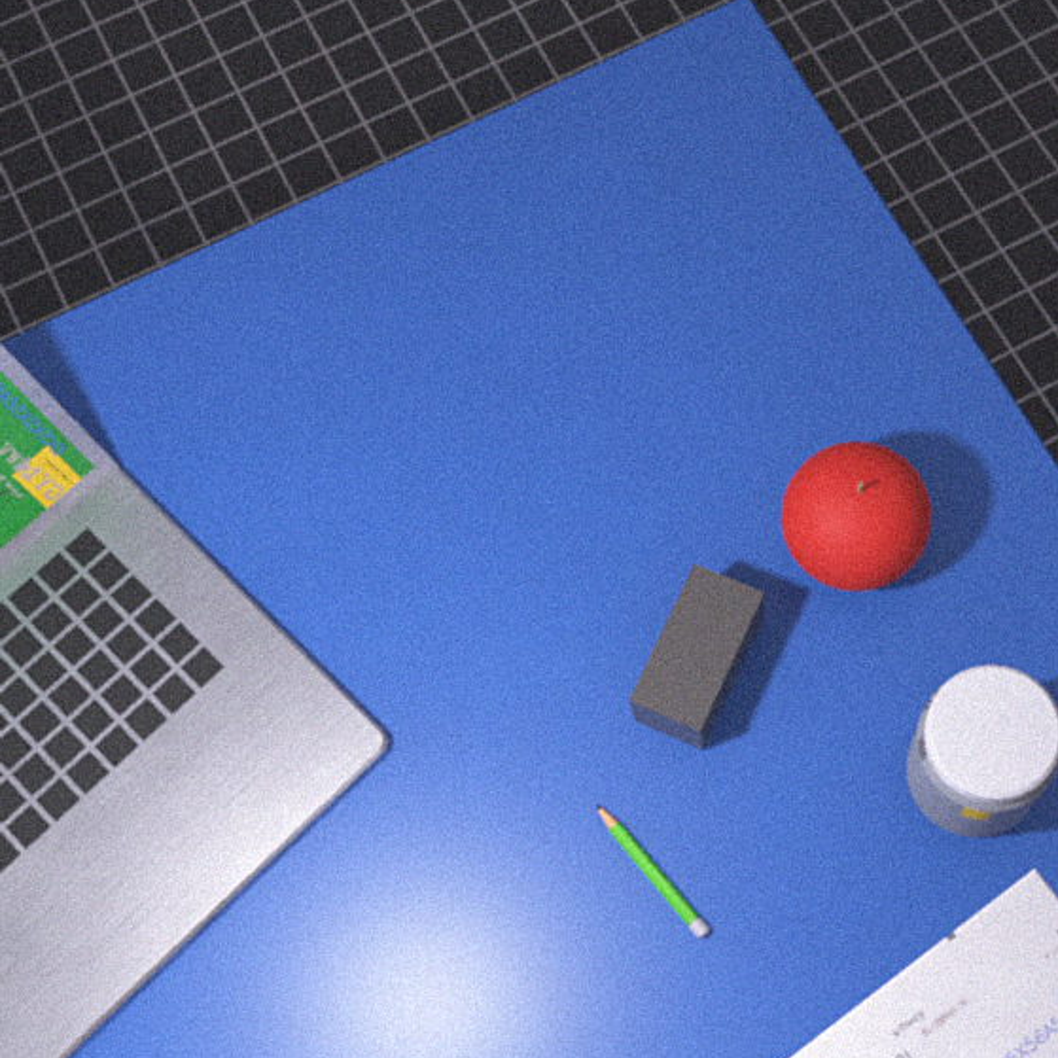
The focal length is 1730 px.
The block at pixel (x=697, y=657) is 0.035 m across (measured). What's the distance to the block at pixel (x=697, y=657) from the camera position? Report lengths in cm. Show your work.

Real span = 3.5 cm (from the question)
Endpoints: (659, 638), (736, 674)
Apparent span = sqrt((736 - 659)^2 + (674 - 638)^2) = 85 px
Distance = focal length * real span / apparent span = 1730 * 3.5 / 85 = 71.2 cm
